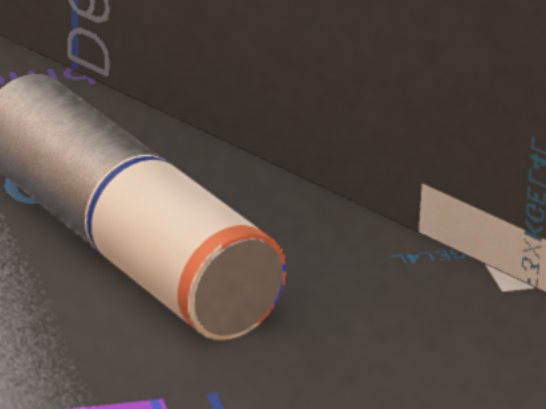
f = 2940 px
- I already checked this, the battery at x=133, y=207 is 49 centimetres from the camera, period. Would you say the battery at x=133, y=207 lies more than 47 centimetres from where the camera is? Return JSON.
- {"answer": true}
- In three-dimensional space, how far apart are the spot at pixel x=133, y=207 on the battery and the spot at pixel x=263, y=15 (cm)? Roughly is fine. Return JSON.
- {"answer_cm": 6}
